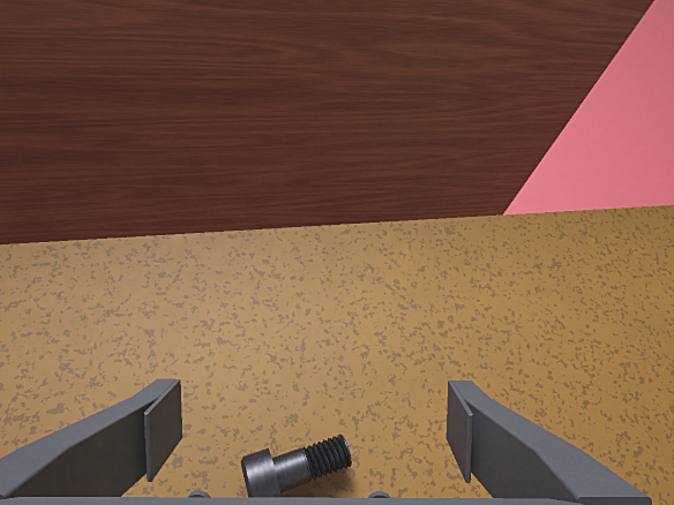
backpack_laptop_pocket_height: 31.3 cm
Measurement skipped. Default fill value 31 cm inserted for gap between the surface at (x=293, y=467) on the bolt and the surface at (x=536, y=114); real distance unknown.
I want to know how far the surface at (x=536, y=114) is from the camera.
About 78.5 cm.

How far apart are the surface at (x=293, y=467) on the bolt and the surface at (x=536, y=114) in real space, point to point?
73.5 cm

